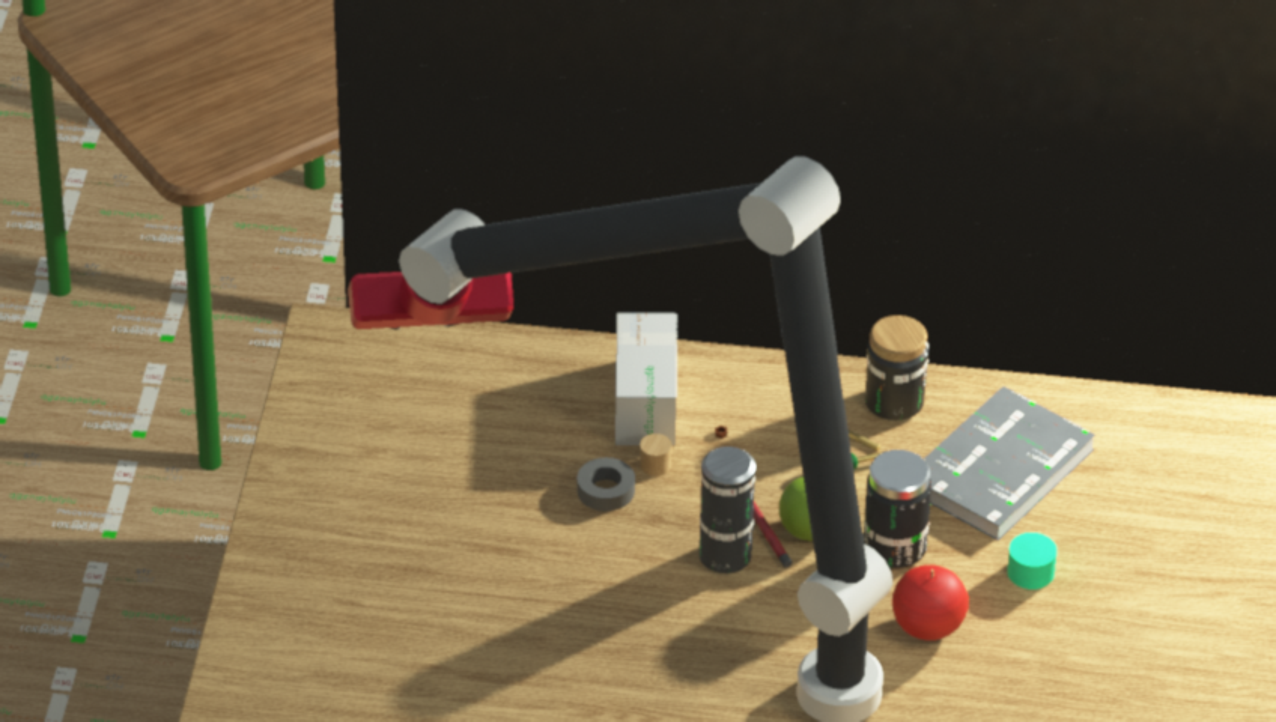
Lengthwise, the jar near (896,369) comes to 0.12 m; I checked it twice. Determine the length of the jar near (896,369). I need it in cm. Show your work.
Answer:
Real span ≈ 12.0 cm (your figure)
No estimate is needed, so the answer is 12.0 cm.
